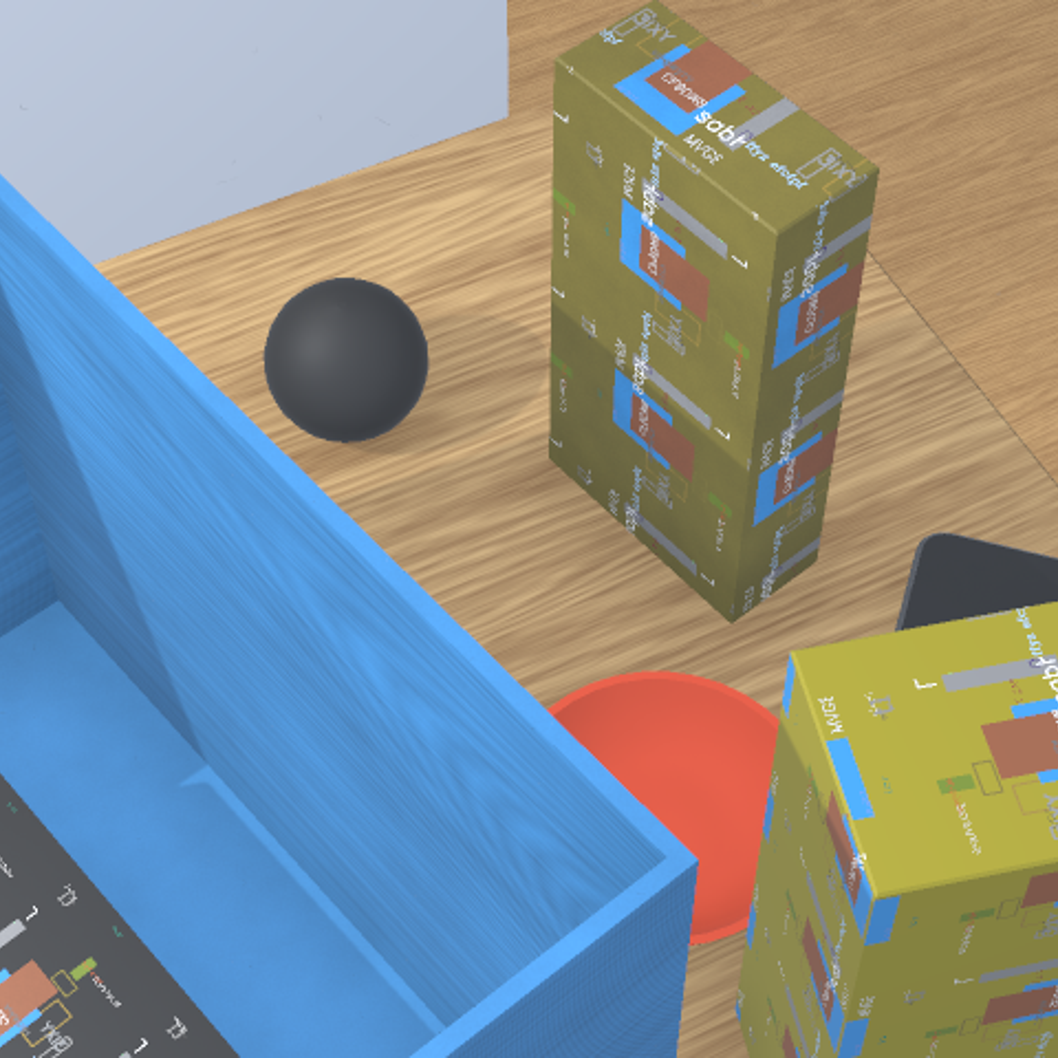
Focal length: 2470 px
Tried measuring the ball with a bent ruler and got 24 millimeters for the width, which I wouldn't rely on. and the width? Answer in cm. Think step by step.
Depth: about 85.0 cm
Edges: (265, 360), (426, 360)
Apparent size = 426 - 265 = 161 px
True size = depth * apparent size / focal length = 85.0 * 161 / 2470 = 5.5 cm
